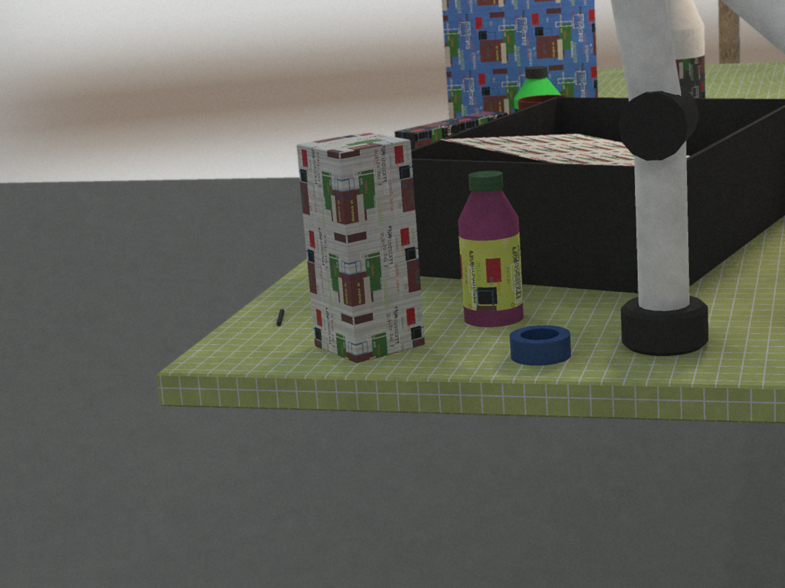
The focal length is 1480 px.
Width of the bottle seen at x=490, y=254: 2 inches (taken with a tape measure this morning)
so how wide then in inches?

2 inches.

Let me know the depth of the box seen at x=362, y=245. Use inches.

47 inches.

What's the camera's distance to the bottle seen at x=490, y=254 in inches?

49 inches.

